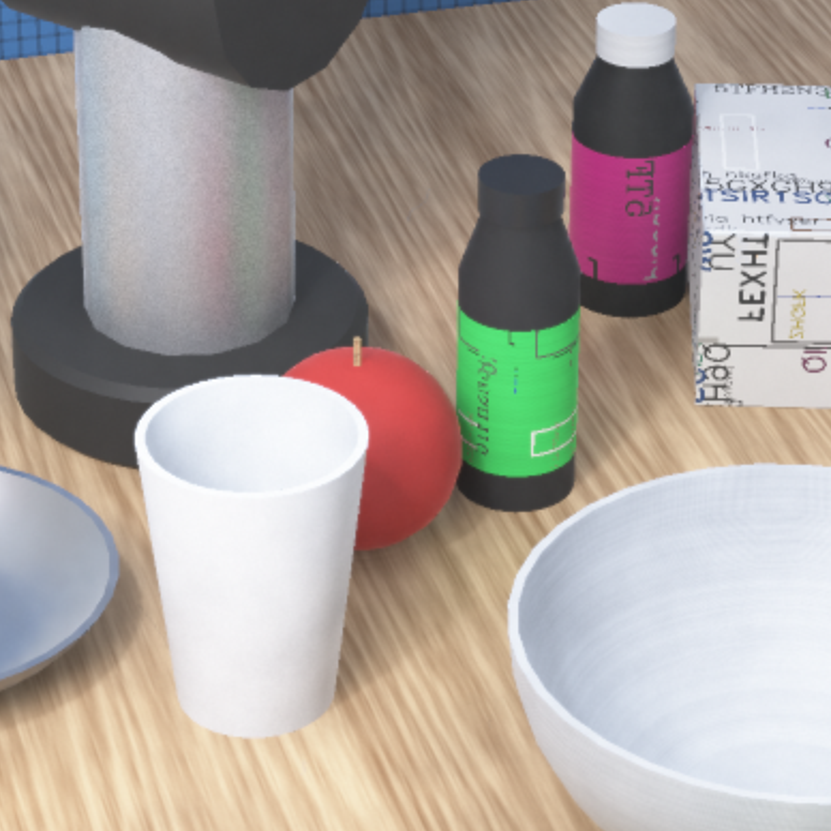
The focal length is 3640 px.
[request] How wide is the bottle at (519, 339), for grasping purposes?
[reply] ~4 cm
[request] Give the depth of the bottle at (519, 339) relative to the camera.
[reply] ~125 cm
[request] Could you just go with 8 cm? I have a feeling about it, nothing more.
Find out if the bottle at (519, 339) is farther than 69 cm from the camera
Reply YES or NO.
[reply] YES
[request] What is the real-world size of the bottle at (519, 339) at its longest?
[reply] ~13 cm
